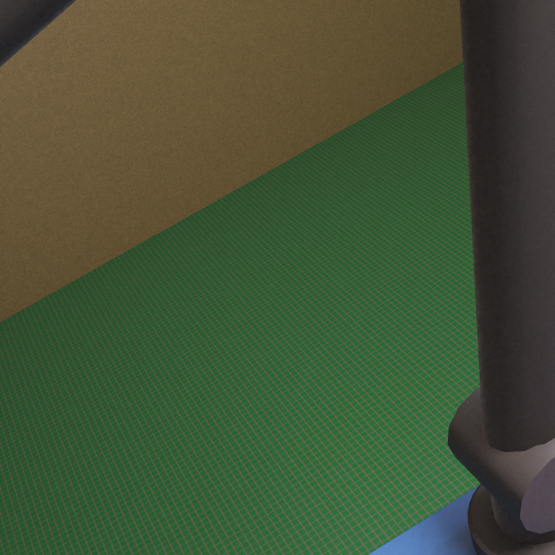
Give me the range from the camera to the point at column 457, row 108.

336 cm

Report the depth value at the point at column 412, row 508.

197 cm

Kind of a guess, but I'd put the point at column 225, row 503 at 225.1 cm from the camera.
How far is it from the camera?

212.4 cm

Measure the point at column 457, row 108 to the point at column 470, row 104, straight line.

287.1 cm

